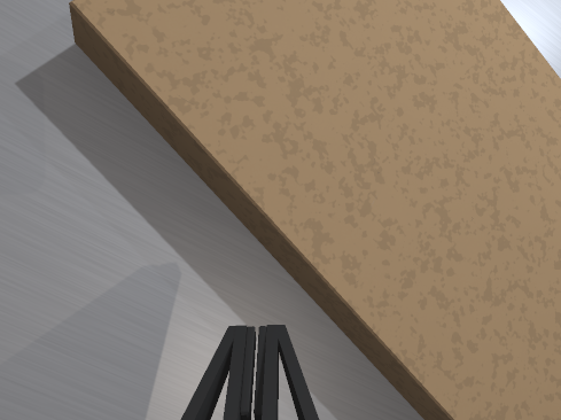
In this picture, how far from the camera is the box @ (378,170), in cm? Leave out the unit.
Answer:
17.9
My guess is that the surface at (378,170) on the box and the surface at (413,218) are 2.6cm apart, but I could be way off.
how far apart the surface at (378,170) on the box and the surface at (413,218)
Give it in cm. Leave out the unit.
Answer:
2.4
